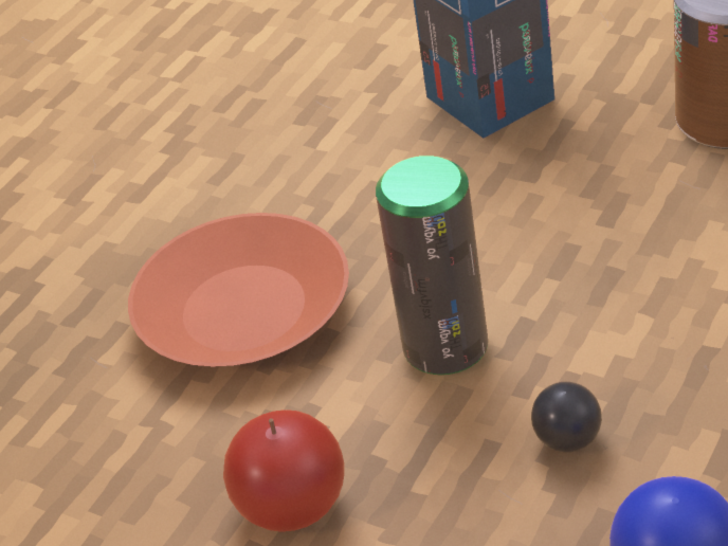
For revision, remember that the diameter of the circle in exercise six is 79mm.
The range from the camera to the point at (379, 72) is 1195mm.
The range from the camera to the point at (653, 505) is 772mm.
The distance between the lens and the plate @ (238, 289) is 1026mm.
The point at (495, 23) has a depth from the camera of 1063mm.
